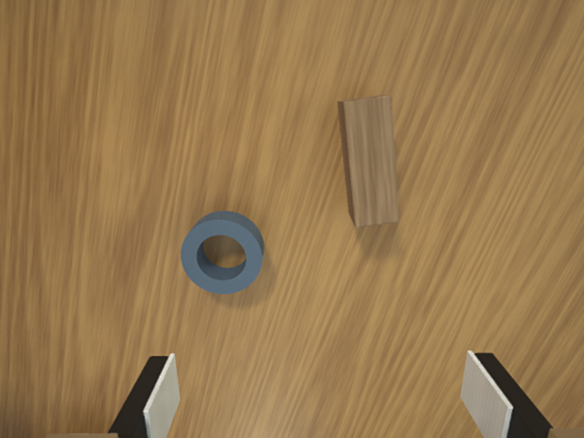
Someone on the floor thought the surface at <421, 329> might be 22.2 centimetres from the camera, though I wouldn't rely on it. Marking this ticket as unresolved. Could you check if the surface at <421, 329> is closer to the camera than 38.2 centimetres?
Yes.
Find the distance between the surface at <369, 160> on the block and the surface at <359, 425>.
22.7 centimetres.
